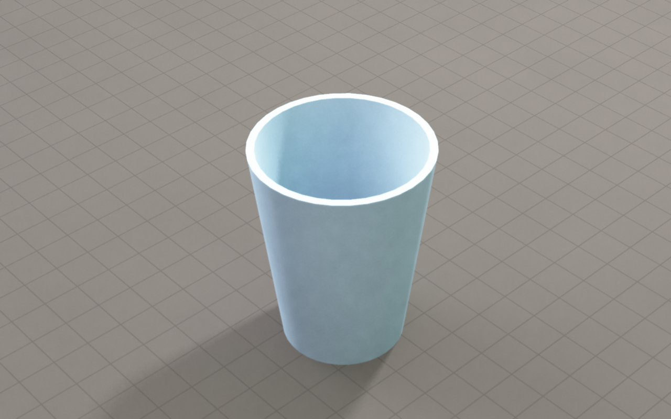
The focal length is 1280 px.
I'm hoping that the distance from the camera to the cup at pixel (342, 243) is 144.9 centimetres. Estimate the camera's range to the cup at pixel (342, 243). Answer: 47.6 centimetres.
